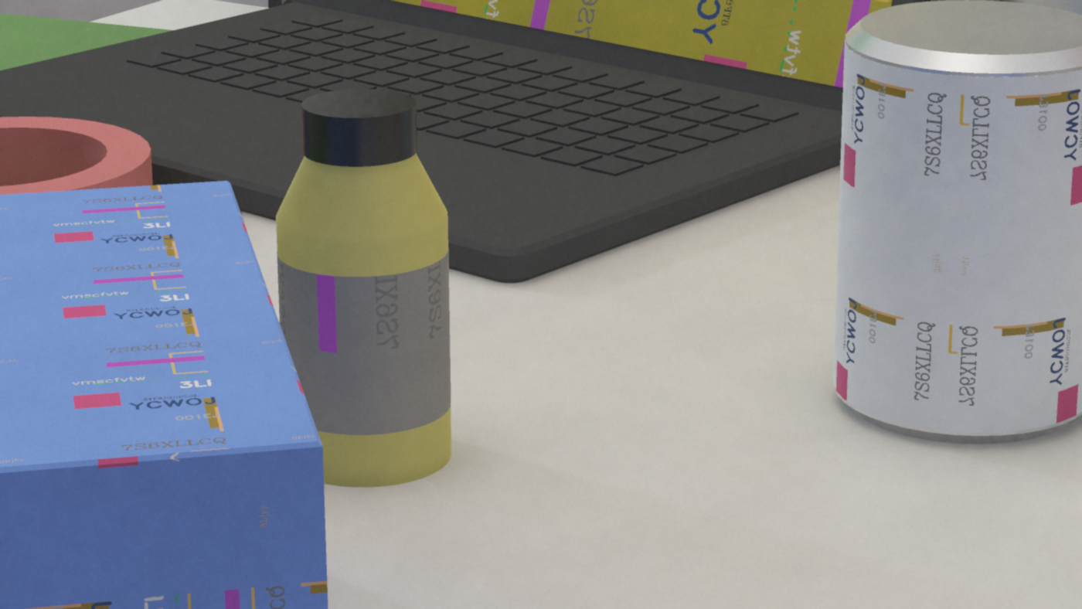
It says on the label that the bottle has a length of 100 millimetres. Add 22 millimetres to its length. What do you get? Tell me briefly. Going by the figure you gave, it's 122 millimetres.
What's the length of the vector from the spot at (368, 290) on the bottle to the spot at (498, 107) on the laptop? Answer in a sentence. The vector from the spot at (368, 290) on the bottle to the spot at (498, 107) on the laptop has a length of 333 millimetres.
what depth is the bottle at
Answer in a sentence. The distance from the camera to the bottle is 646 millimetres.
